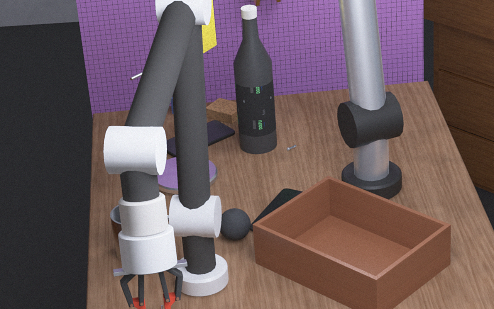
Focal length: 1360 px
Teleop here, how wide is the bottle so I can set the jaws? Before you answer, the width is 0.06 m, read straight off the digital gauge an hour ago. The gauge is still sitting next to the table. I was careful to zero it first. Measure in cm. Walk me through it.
Real span: about 6.0 cm (from the question)
Answer: 6.0 cm
